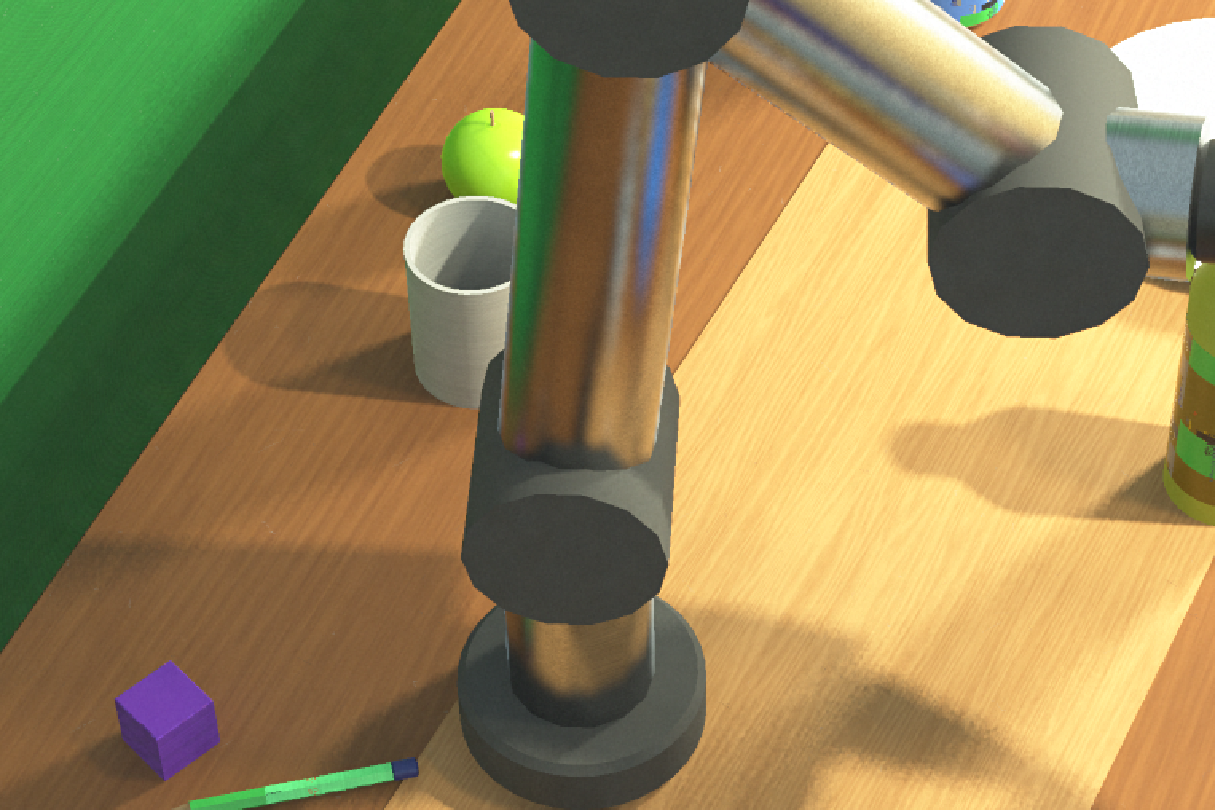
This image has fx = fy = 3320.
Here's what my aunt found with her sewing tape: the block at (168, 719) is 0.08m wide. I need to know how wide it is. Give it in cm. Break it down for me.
Real size = 8.0 cm, as given
There's nothing to calculate: the width is 8.0 cm.
